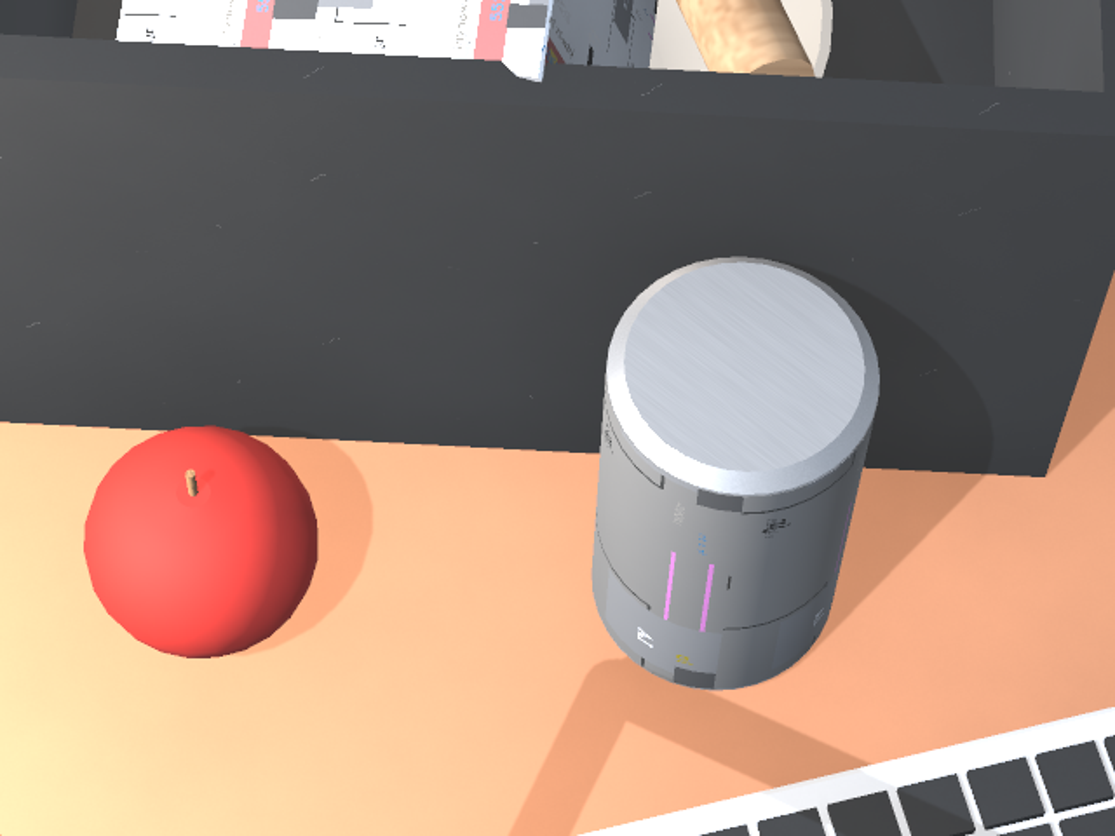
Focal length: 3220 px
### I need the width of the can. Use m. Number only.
0.064

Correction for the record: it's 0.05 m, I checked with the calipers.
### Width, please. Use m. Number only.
0.05

